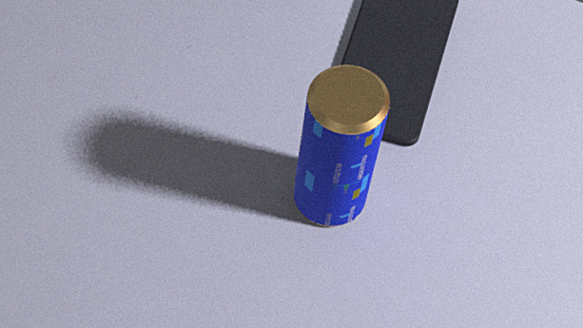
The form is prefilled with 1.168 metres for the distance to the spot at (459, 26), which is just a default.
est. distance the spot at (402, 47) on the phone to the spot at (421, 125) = 0.072 metres
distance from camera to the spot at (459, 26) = 1.002 metres
